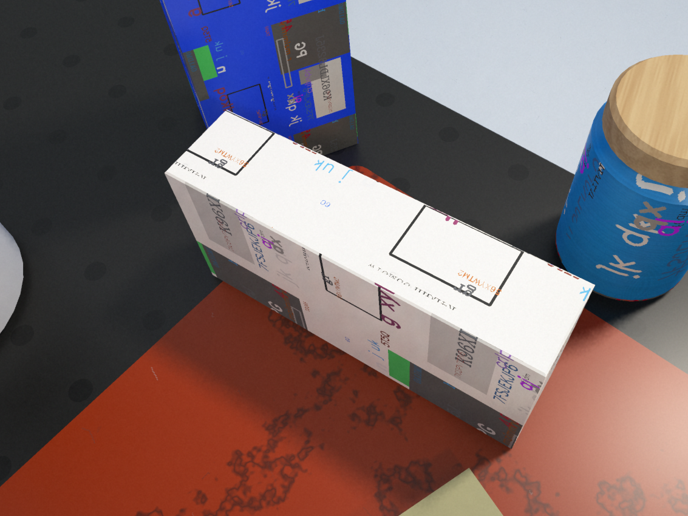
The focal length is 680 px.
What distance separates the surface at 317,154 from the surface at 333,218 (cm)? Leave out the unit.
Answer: 3
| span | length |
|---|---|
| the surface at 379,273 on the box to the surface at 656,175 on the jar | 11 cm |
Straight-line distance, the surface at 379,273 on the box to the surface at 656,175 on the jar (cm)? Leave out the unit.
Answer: 11
